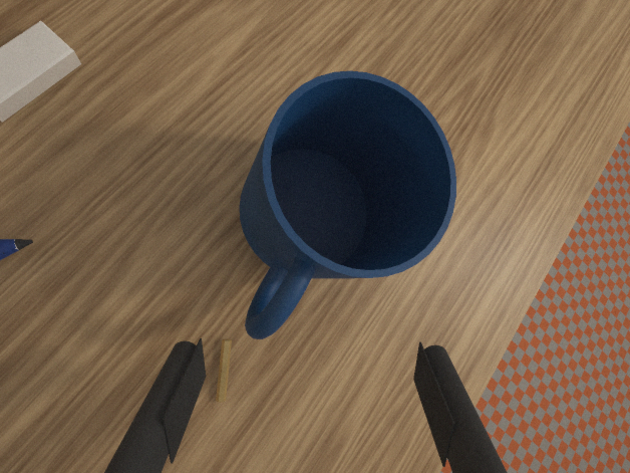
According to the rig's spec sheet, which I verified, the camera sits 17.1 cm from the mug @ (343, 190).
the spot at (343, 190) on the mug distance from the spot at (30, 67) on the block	13 cm
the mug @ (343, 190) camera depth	17.1 cm
